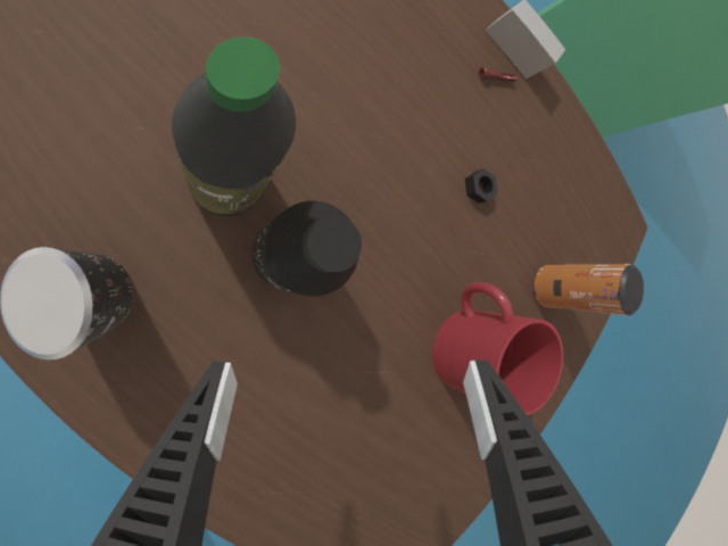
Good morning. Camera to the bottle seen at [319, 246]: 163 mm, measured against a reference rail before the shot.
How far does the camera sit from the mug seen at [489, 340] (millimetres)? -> 263
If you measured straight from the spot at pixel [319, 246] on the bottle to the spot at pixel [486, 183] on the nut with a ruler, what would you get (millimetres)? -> 228
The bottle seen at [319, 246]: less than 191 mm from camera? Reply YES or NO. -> YES
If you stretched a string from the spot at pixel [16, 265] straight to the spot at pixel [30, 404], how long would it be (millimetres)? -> 839
